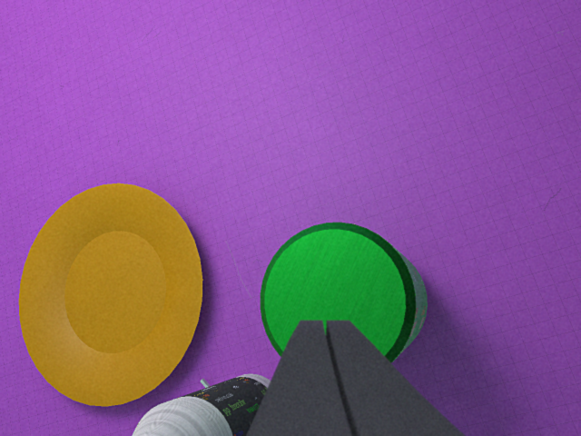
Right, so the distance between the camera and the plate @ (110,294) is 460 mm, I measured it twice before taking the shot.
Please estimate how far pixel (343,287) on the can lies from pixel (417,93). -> 212 mm
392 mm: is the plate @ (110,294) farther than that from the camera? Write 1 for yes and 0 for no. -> 1
